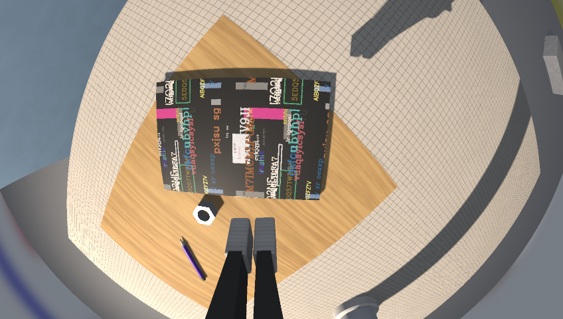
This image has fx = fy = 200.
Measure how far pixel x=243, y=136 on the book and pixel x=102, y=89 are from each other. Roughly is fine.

~22 cm

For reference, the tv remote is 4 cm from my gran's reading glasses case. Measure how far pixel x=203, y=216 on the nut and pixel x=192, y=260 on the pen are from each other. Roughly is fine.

About 9 cm apart.

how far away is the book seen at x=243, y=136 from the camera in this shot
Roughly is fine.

The book seen at x=243, y=136 sits about 21 cm away.

